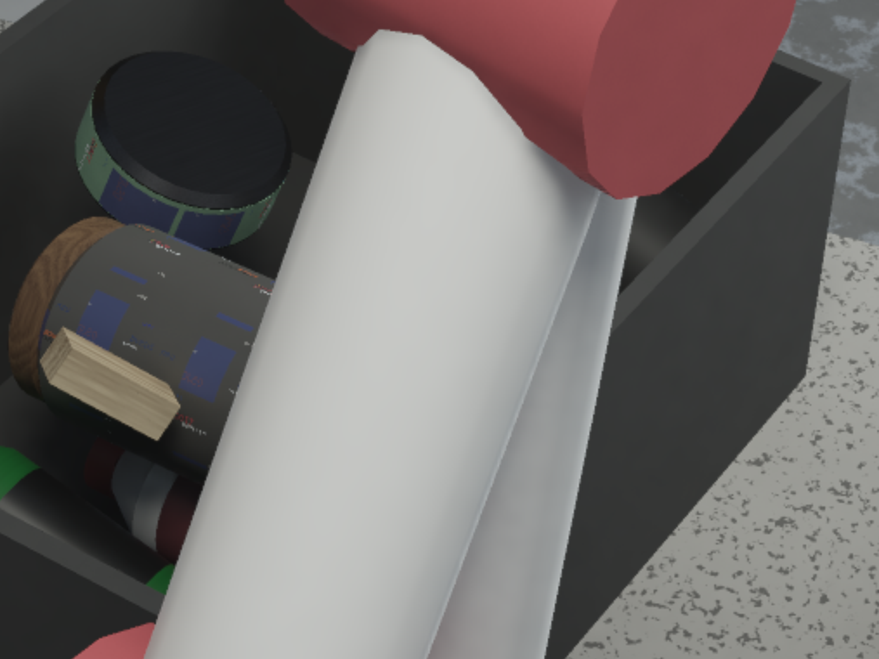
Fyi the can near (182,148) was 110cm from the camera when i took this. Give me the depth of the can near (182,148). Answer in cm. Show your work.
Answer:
Distance = 110.0 cm, as given
No estimate is needed, so the answer is 110.0 cm.
